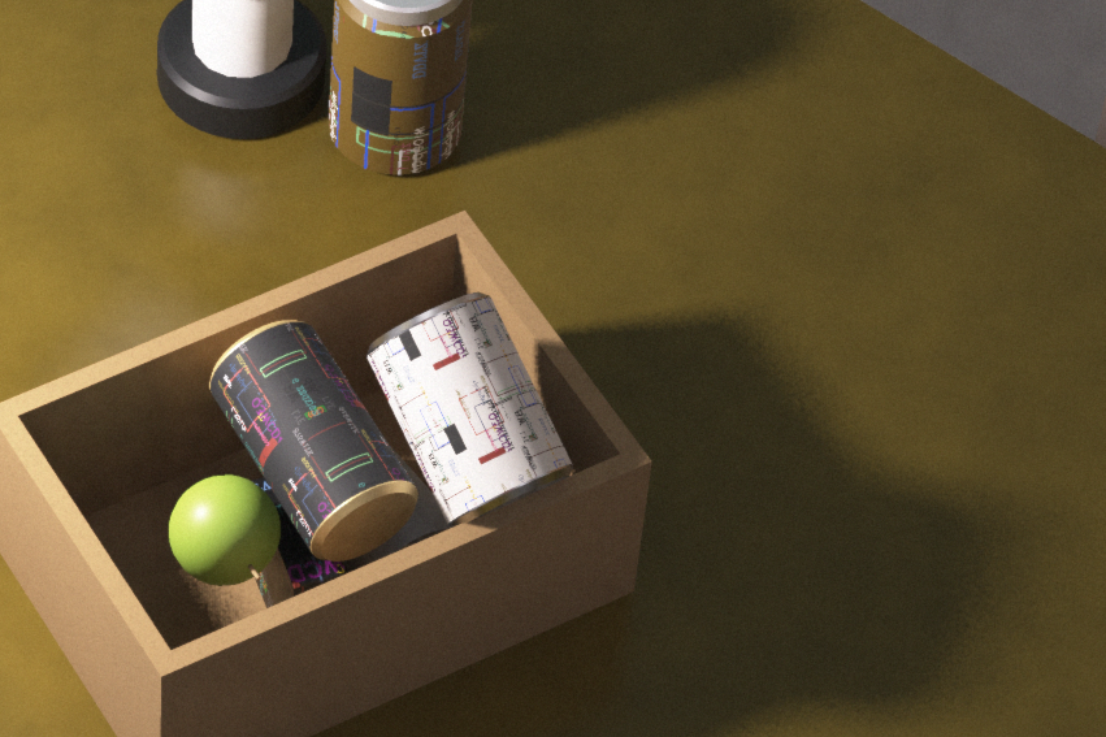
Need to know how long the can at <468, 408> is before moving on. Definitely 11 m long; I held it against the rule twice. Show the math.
11 m can't be right, so I'll go by the picture.
Distance ≈ 261.7 cm
Edges: (422, 313), (513, 500)
Span in the image = √((513 − 422)² + (500 − 313)²) = 208 px
Focal length ≈ 4930 px
Real span = distance × span in the image ÷ focal length = 261.7 × 208 ÷ 4930 = 11.0 cm
